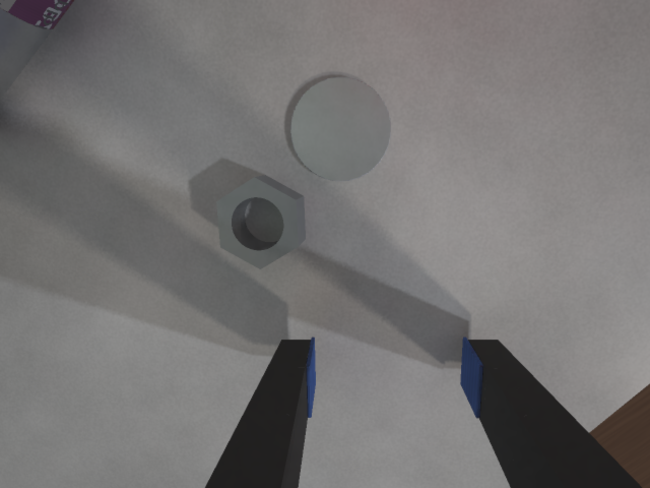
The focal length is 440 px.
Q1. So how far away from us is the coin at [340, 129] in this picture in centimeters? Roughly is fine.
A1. 11 centimetres

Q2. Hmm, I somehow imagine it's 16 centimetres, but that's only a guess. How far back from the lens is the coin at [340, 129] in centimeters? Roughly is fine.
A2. 11 centimetres

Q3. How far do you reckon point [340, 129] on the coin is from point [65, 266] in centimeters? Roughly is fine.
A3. 9 centimetres

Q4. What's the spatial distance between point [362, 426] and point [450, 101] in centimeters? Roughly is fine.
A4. 9 centimetres

